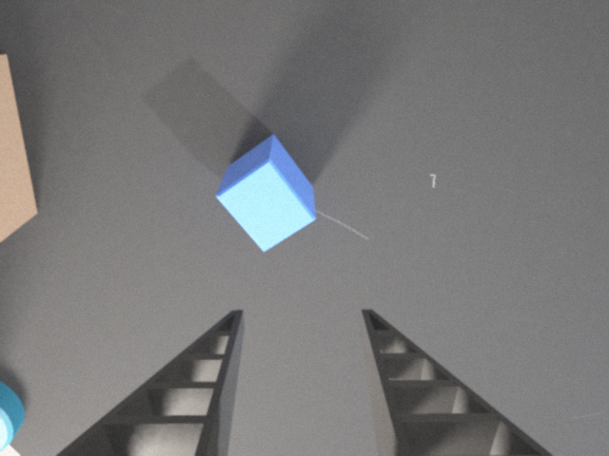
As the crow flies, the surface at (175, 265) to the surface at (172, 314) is 0.045 meters.
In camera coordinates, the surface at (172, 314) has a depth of 0.328 meters.
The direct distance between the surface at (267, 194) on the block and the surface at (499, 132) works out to 0.153 meters.
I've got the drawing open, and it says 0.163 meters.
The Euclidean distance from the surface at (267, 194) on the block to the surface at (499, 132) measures 0.163 meters.
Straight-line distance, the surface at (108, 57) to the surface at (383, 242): 0.222 meters.
